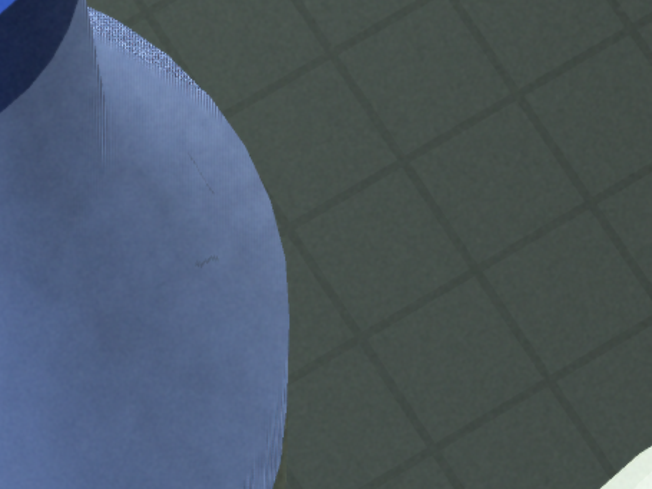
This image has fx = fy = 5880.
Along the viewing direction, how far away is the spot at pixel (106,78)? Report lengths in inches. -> I'd estimate 17.8 inches.
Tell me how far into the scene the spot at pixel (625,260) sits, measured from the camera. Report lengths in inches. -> I'd say 24.9 inches.
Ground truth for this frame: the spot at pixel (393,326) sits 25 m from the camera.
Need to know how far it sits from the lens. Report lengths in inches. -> It looks closer to 24.8 inches, so I'd double-check that 25 m.
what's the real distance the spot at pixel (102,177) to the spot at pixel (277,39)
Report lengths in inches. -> Around 7.8 inches, point to point.
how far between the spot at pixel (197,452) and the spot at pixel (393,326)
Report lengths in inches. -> Just about 6.3 inches.
